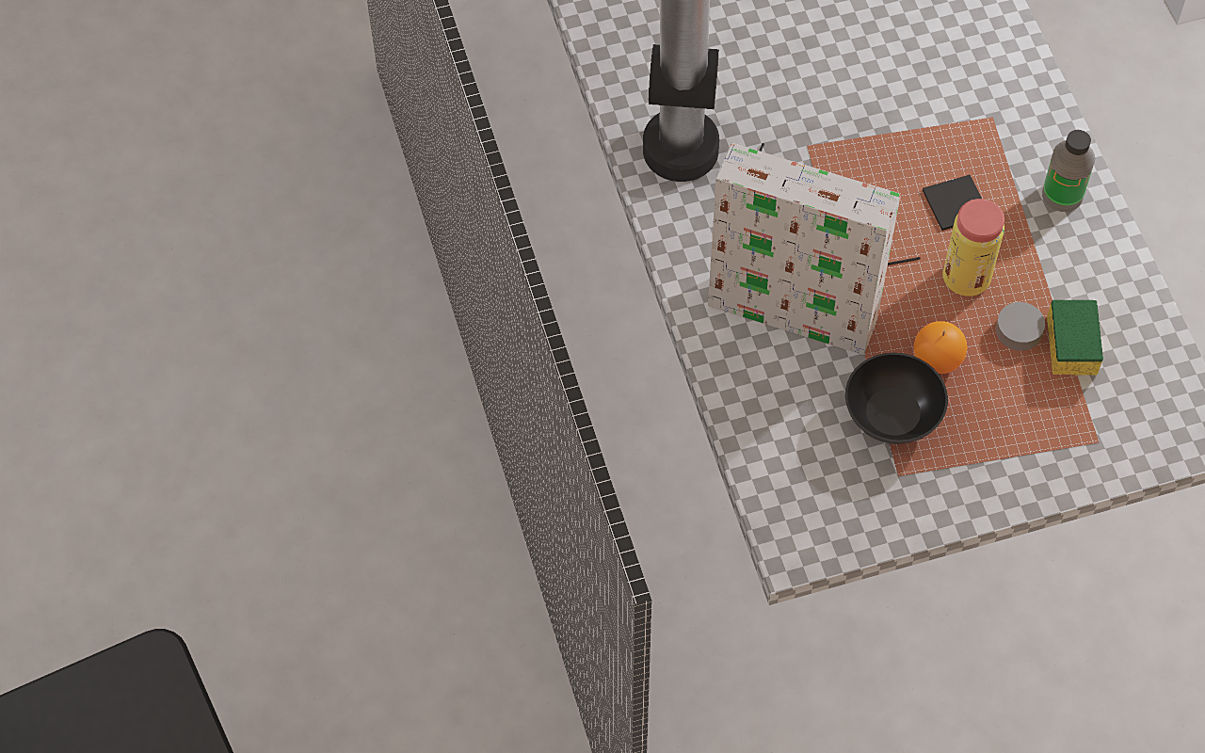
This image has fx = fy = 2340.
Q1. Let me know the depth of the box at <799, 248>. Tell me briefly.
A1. 276 cm from the camera.

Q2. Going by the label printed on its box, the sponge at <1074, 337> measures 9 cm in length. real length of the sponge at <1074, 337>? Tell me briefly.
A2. No need to estimate: it's 9 cm.

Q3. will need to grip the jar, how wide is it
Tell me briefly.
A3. 6 cm

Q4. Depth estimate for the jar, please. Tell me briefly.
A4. 275 cm from the camera.

